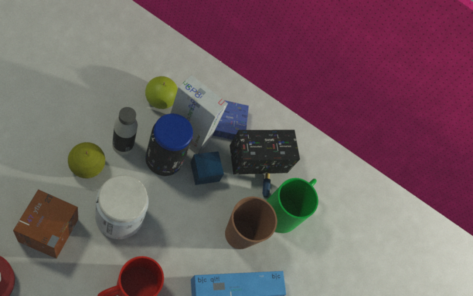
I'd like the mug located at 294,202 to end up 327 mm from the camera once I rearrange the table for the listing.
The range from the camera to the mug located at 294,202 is 1093 mm.
